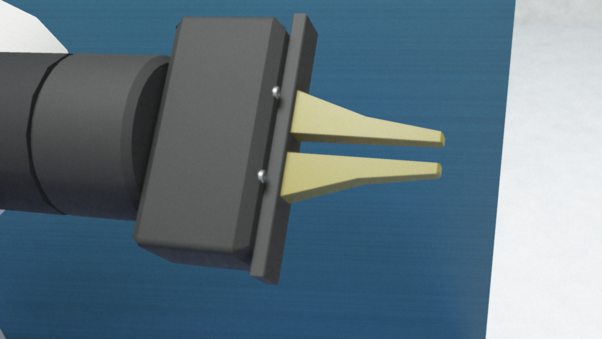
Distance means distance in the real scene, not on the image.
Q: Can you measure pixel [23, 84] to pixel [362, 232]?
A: 38.8 cm
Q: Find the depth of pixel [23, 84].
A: 33.8 cm
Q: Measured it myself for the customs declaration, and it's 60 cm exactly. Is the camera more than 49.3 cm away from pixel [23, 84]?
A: yes
